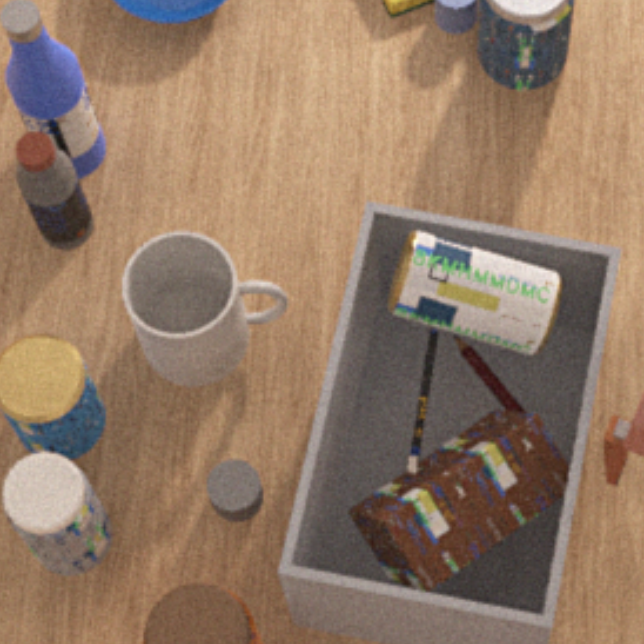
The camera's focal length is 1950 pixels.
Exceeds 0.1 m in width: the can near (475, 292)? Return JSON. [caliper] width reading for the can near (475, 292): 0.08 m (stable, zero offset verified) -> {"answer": false}
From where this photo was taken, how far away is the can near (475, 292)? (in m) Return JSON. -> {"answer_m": 1.78}
